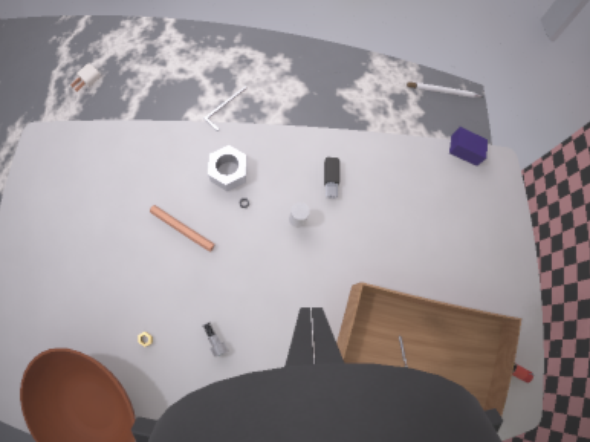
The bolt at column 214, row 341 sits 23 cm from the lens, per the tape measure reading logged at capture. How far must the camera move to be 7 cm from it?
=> That would be 16 cm.
